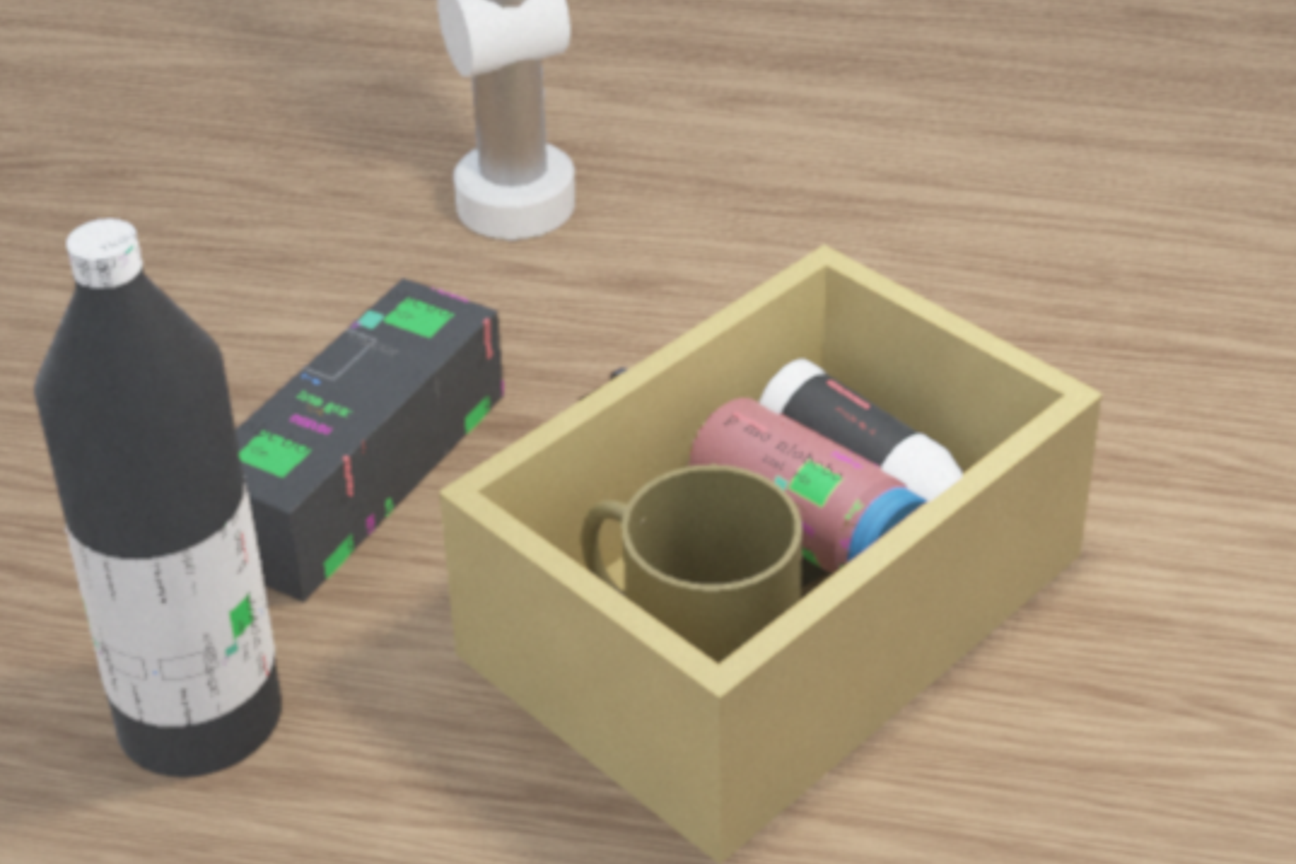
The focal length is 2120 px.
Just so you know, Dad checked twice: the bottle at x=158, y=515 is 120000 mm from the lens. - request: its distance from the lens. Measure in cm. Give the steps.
120000 mm can't be right, so I'll go by the picture.
Real span ≈ 8.3 cm
Edge pixels: (66, 519), (242, 476)
Span in the image = √((242 − 66)² + (519 − 476)²) = 181 px
Depth = focal length × real span / span in the image = 2120 × 8.3 / 181 = 97.2 cm
